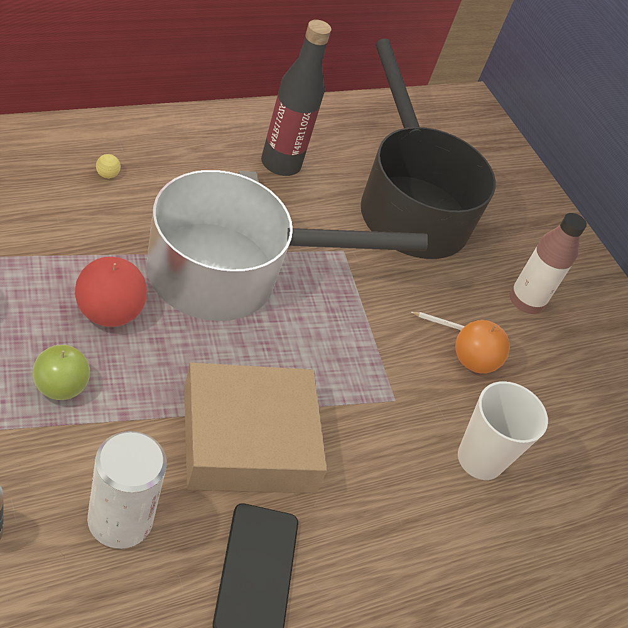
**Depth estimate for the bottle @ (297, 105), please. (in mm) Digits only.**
1310

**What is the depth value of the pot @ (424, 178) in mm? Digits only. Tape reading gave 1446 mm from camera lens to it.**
1446

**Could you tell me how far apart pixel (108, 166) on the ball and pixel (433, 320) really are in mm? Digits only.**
467

